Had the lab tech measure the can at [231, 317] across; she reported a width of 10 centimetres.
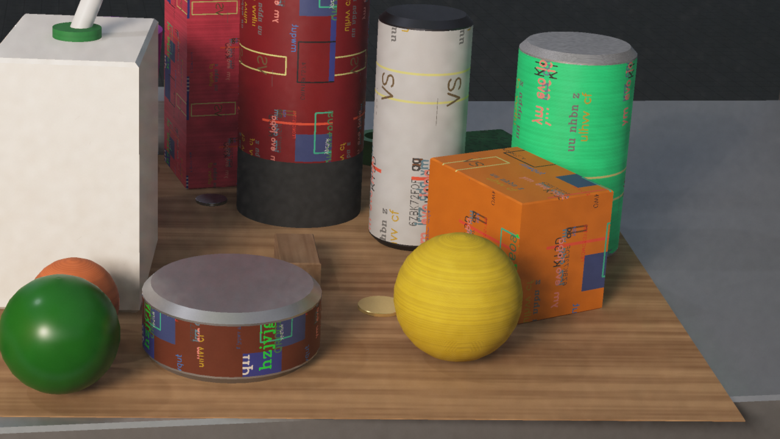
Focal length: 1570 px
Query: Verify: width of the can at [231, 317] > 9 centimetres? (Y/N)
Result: Y
